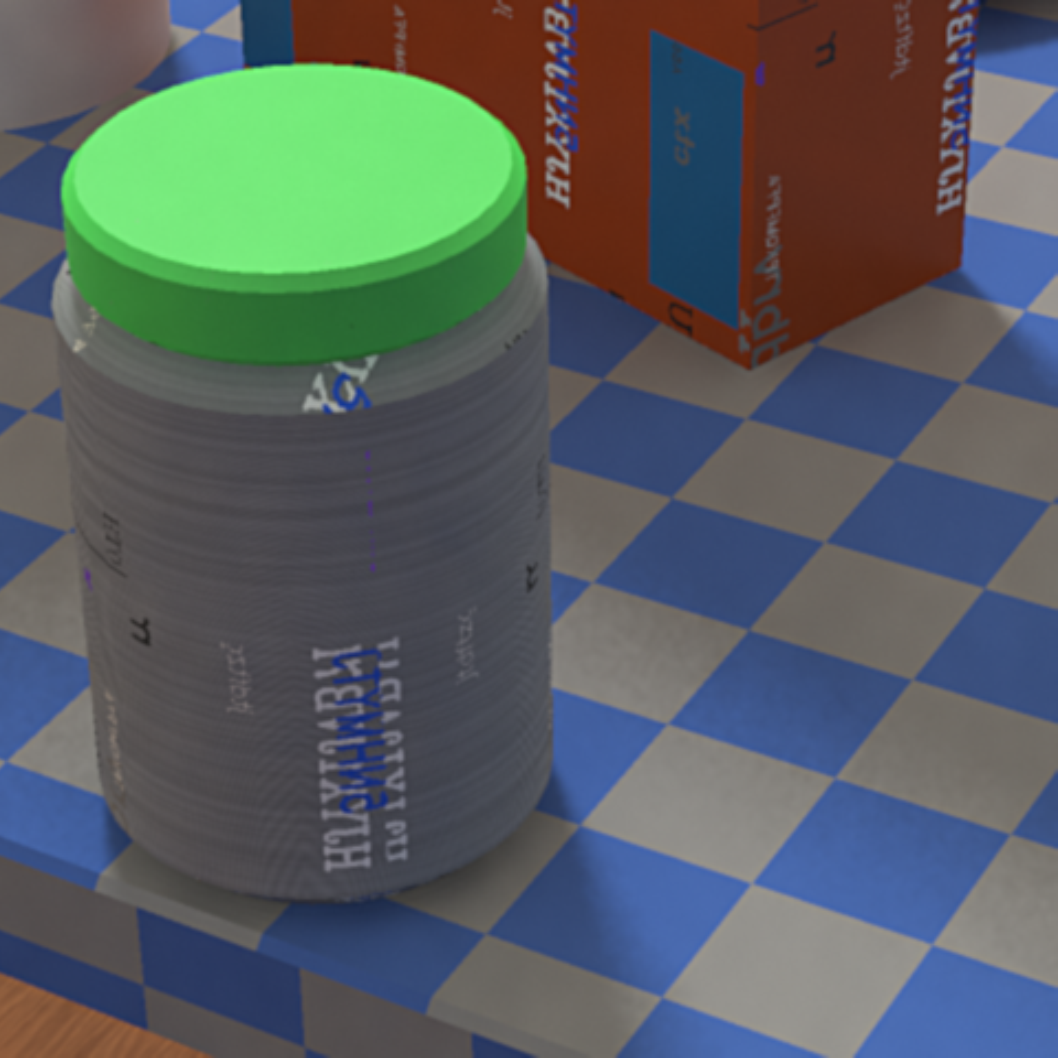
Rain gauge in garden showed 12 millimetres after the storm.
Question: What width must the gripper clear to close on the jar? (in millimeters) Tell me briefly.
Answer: For the jar, the width is 71 millimetres.

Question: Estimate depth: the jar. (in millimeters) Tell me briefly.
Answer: Relative to the camera, the jar sits at a depth of 505 millimetres.

